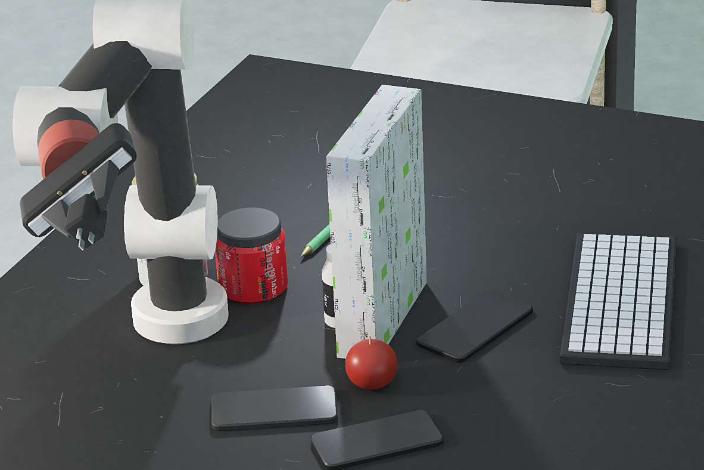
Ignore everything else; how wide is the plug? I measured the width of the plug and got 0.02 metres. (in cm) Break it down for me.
Actual size = 2.0 cm, as given
Answer: 2.0 cm
